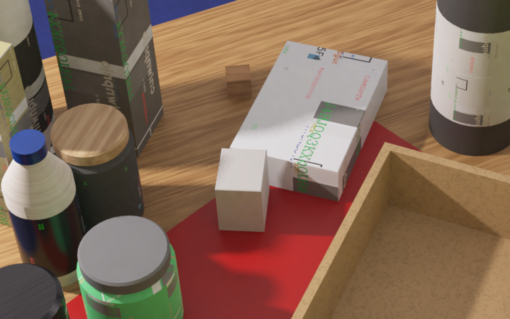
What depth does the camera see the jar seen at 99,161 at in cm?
110.3

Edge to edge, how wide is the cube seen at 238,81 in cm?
2.4

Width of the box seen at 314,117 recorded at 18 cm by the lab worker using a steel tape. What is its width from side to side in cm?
18

